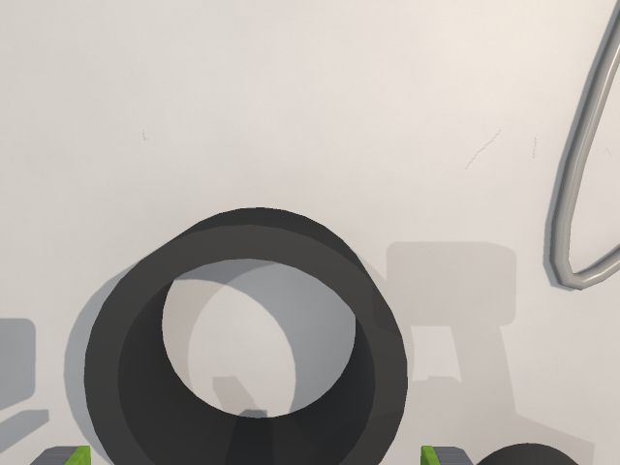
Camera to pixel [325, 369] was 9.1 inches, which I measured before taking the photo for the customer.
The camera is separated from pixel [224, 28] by 8.1 inches.
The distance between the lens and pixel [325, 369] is 9.1 inches.
